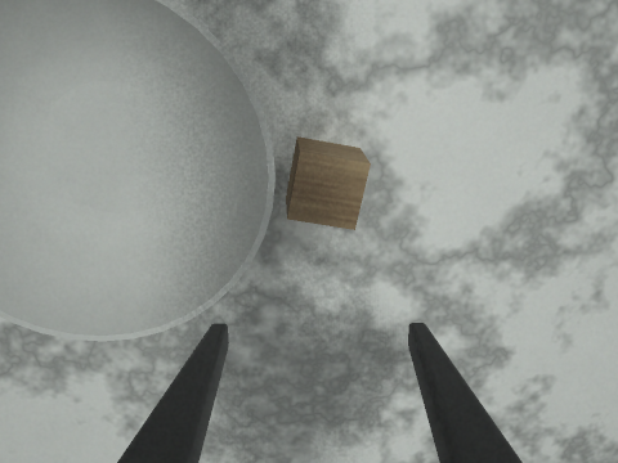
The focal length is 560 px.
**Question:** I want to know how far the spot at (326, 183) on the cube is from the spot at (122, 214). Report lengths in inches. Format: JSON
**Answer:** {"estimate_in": 4.3}

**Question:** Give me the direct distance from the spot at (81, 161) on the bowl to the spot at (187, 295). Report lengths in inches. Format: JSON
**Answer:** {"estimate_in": 3.4}

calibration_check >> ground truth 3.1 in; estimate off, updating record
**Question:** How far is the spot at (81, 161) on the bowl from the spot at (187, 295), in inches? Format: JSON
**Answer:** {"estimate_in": 3.1}

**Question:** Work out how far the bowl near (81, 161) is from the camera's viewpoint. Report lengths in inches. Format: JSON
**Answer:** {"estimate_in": 10.2}

